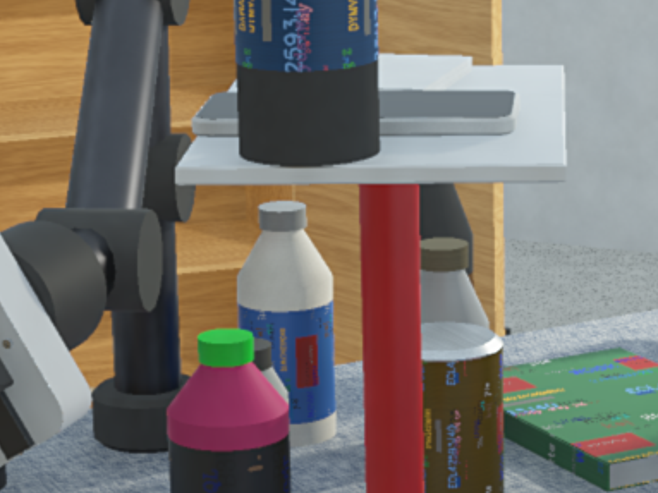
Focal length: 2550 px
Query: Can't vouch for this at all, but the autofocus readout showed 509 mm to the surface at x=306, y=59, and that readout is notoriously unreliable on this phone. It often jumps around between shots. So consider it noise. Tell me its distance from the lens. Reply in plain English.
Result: I'd say 1043 mm.
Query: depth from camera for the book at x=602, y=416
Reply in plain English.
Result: It's 1603 mm away.
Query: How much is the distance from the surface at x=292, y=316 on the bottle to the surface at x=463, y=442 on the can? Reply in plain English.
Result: Straight line: 234 mm.
